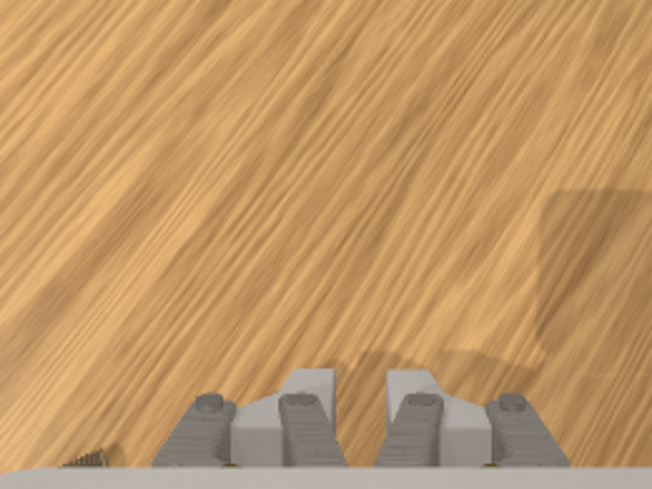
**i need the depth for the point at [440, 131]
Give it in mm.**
~215 millimetres.

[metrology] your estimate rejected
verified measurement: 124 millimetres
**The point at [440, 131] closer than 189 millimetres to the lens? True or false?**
True.

